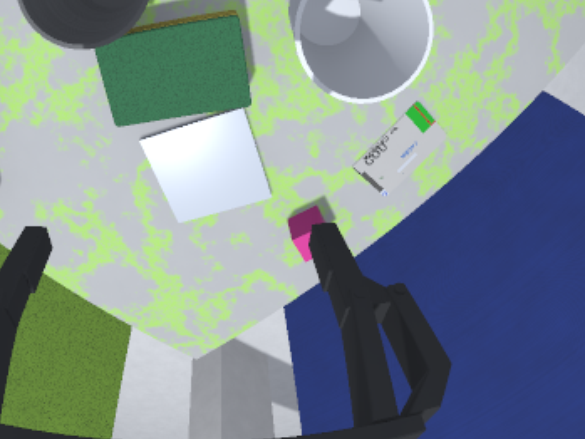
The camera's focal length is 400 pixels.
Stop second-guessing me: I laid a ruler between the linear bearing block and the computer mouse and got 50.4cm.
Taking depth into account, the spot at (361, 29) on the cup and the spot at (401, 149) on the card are 12.4cm apart.
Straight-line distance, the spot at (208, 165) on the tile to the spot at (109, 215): 11.3cm.
